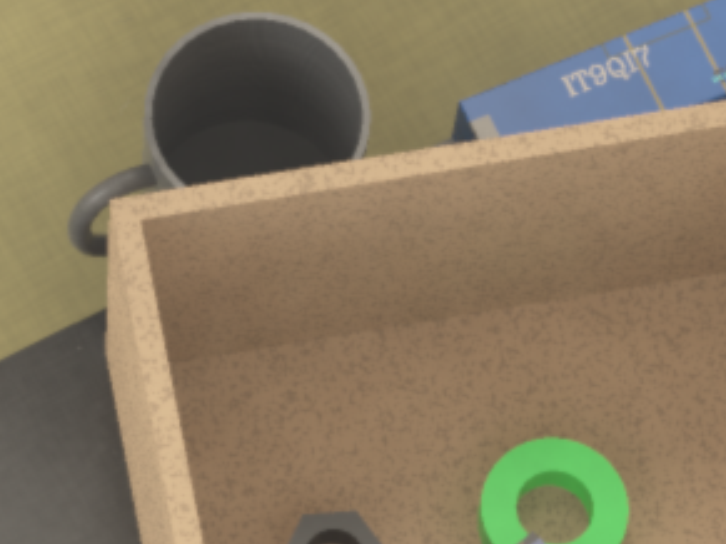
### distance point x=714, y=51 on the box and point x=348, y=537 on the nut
0.26 metres

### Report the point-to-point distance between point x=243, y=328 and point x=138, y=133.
0.11 metres

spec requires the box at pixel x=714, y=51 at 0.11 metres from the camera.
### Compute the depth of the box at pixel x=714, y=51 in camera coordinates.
1.98 metres

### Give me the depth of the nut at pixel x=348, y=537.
1.91 metres

